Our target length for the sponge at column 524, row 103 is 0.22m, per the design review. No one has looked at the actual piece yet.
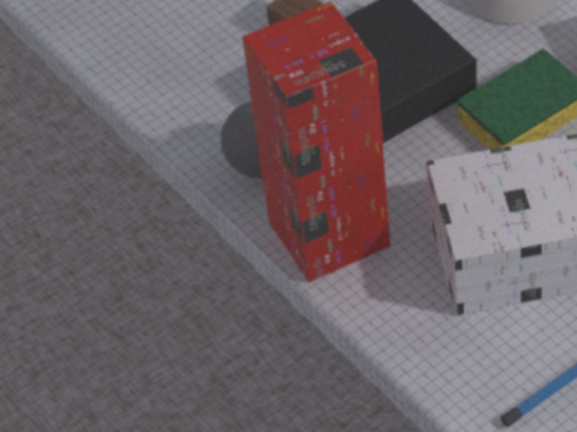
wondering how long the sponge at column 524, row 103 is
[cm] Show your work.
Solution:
Distance ≈ 164.6 cm
Edge pixels: (473, 134), (573, 75)
Span in pixels = √((573 − 473)² + (134 − 75)²) = 116 px
Focal length ≈ 2150 px
True span = distance × span in pixels ÷ focal length = 164.6 × 116 ÷ 2150 = 8.9 cm
